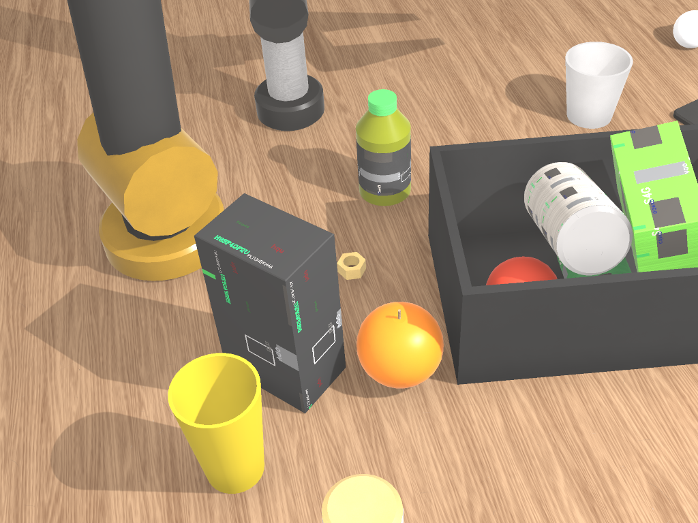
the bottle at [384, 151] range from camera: 919 millimetres
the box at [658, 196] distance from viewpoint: 745 millimetres
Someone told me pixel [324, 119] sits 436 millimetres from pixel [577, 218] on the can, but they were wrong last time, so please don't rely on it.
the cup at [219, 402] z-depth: 721 millimetres
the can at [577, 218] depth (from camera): 733 millimetres
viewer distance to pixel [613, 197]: 902 millimetres
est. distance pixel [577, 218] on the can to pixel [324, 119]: 449 millimetres
